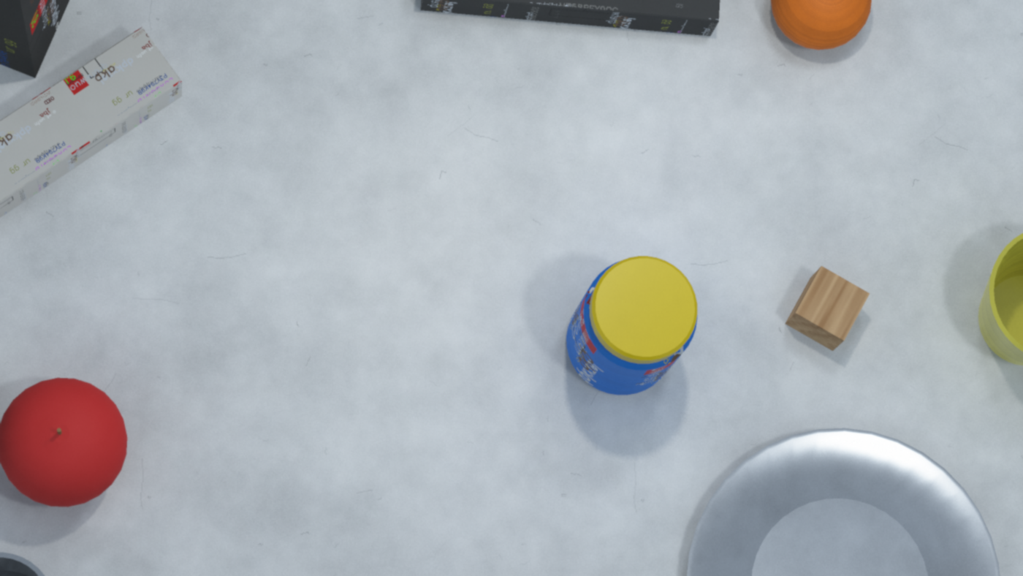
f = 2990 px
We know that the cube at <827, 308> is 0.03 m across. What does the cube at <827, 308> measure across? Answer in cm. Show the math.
True size ≈ 3.0 cm (from the question)
There's nothing to calculate: the width is 3.0 cm.
